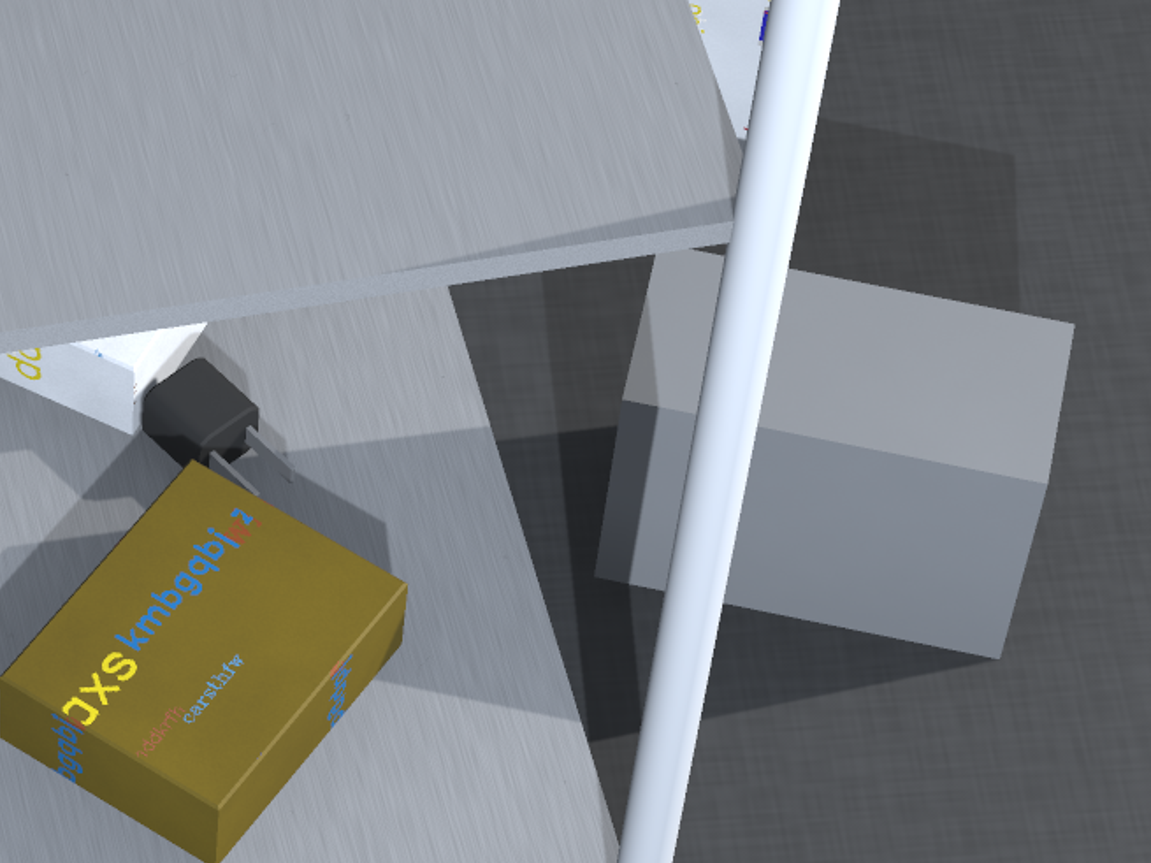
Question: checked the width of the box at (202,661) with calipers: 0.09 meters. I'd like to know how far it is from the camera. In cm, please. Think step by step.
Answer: Physical span = 9.0 cm, as given
Opposite edges: (94, 570), (312, 751)
Span in the image = √((312 - 94)² + (751 - 570)²) = 283 px
Focal length ≈ 5240 px
Distance from the camera = focal length × physical span / span in the image = 5240 × 9.0 / 283 = 166.6 cm
